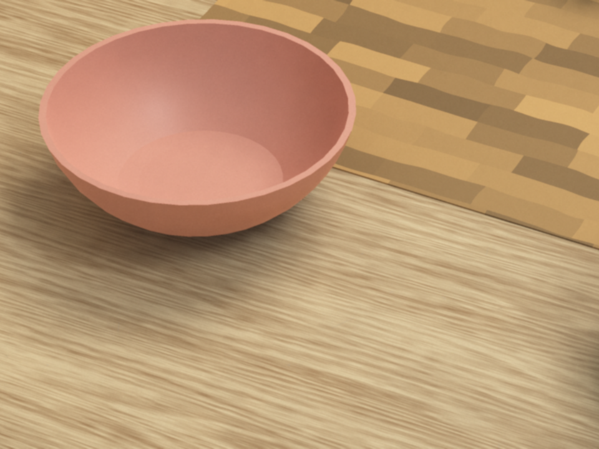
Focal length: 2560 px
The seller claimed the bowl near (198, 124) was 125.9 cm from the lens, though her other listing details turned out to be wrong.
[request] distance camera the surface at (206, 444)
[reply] 94.7 cm.
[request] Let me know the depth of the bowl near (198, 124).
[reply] 109.3 cm.
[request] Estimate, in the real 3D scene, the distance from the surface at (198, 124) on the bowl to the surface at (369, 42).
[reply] 10.3 cm.
